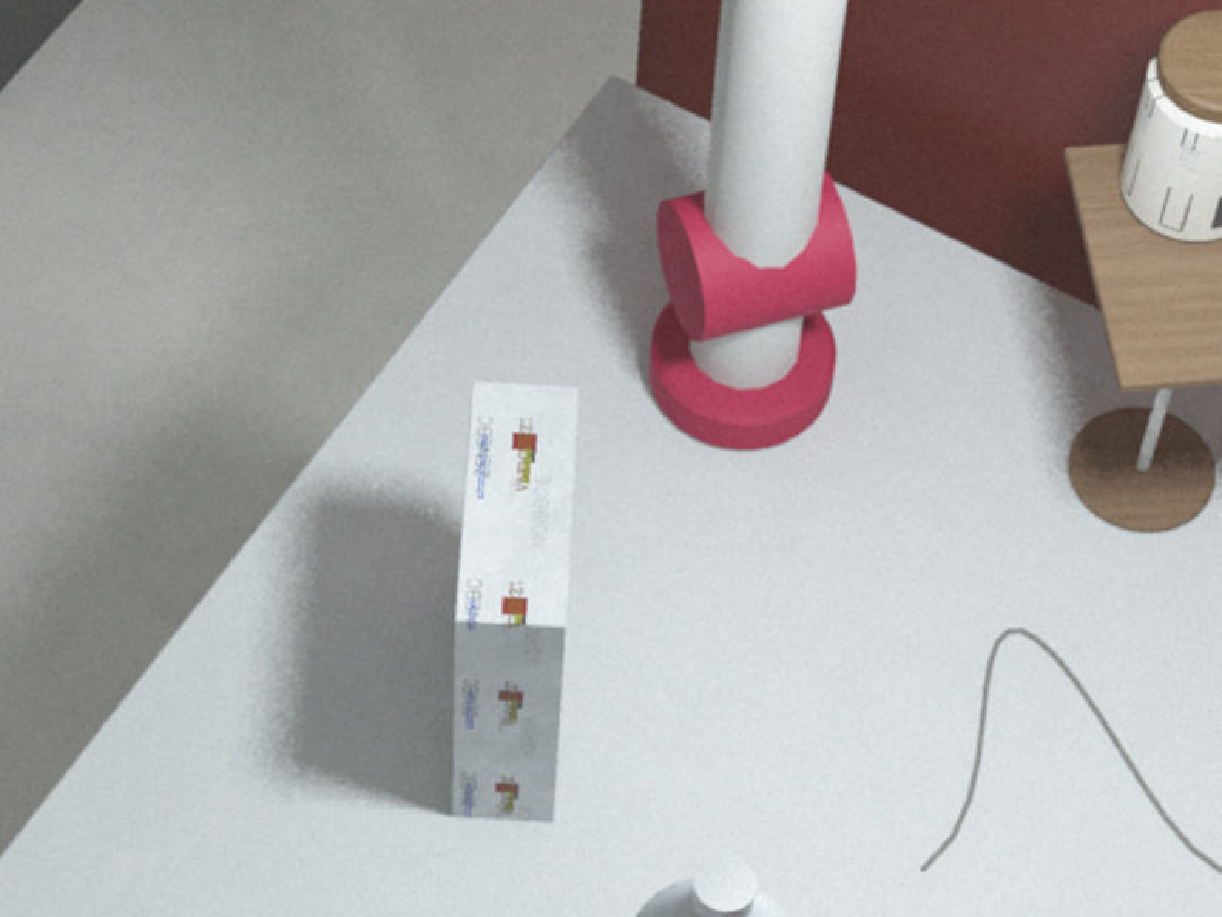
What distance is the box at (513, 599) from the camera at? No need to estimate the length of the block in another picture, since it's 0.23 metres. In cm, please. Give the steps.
Real span ≈ 5.7 cm
Edge pixels: (458, 598), (565, 604)
Apparent span = √((565 − 458)² + (604 − 598)²) = 107 px
Focal length ≈ 3630 px
Depth = focal length × real span / apparent span = 3630 × 5.7 / 107 = 193.4 cm
